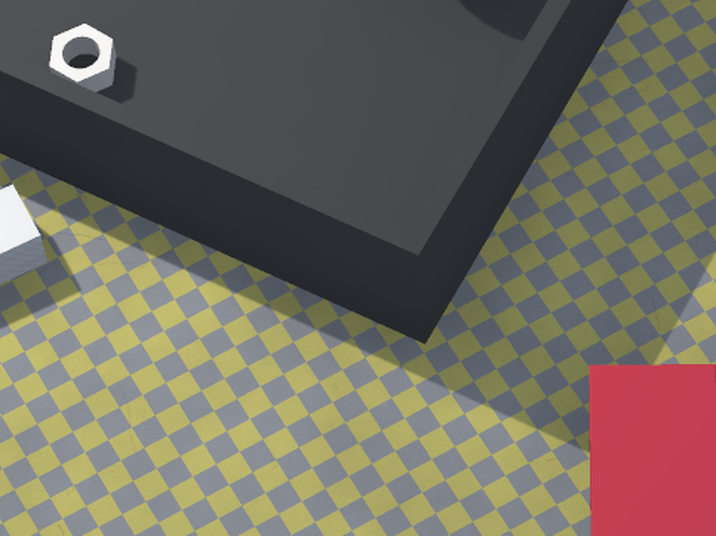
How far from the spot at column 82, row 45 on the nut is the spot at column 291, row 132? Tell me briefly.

Approximately 0.3 ft.

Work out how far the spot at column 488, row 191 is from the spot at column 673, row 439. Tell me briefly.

Roughly 0.4 ft in a straight line.

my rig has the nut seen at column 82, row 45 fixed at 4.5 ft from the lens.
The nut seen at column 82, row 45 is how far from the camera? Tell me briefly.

4.5 ft, as you mentioned.

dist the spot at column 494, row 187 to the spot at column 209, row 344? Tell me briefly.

0.4 ft

